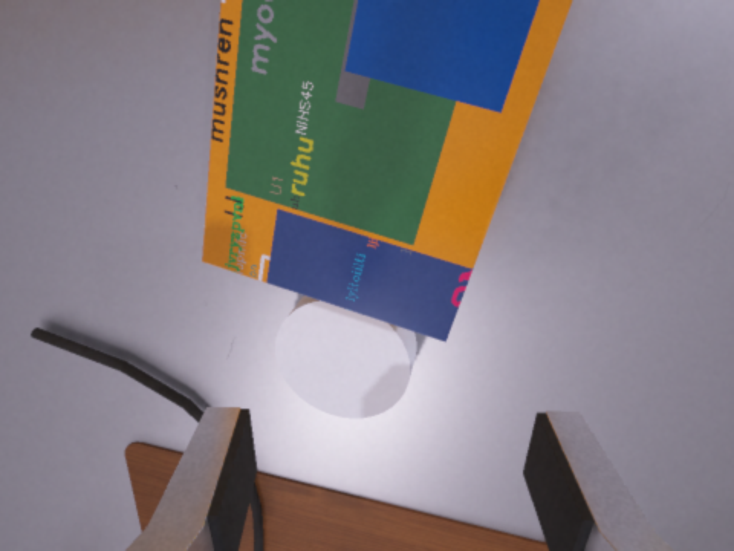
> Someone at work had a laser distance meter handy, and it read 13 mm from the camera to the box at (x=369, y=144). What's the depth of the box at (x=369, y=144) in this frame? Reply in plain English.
It looks closer to 13 centimetres, so I'd double-check that 13 mm.
